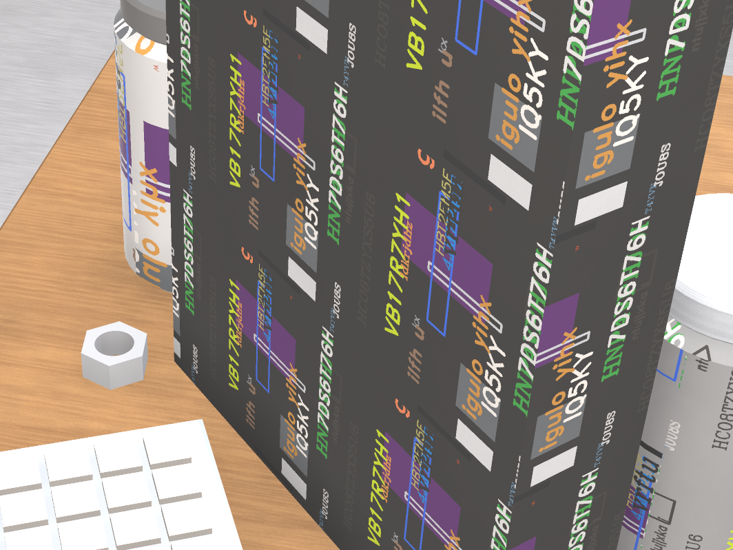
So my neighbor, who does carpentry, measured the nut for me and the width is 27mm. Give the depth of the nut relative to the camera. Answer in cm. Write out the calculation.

Physical size = 2.7 cm, as given
Edges: (81, 356), (147, 354)
Size in pixels = √((147 − 81)² + (356 − 354)²) = 66 px
Focal length ≈ 1510 px
Distance from the camera = focal length × physical size / size in pixels = 1510 × 2.7 / 66 = 61.8 cm
